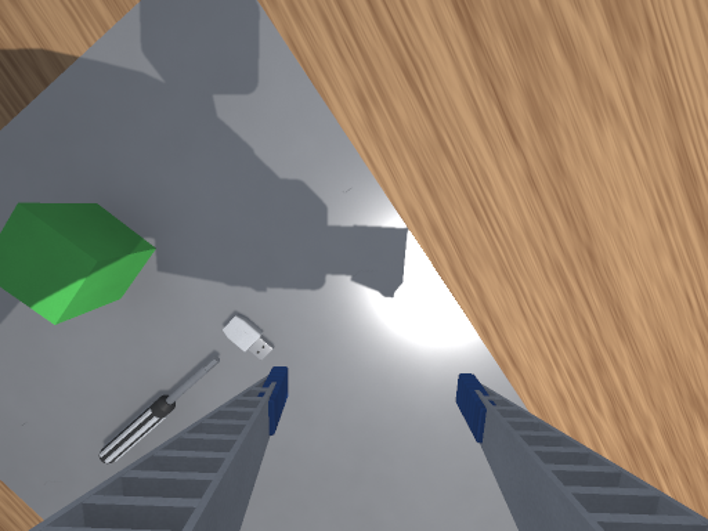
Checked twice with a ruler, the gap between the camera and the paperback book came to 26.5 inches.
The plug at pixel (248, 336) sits 7.7 inches from the camera.
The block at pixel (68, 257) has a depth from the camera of 5.9 inches.
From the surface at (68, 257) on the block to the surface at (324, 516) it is 9.6 inches.
